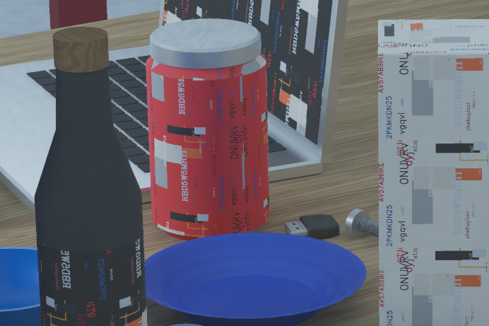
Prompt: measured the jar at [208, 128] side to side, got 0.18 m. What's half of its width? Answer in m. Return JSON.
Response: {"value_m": 0.09}

